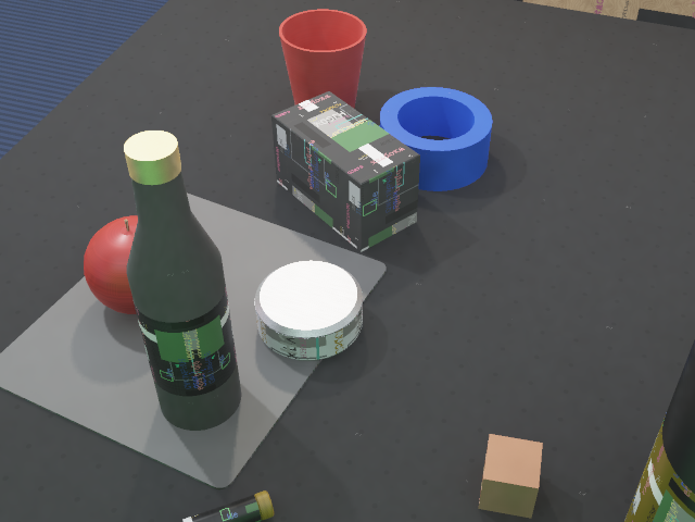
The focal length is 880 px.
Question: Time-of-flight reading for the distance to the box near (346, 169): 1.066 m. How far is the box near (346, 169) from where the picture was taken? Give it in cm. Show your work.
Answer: Depth = 106.6 cm (from the question)
No estimate is needed, so the answer is 106.6 cm.
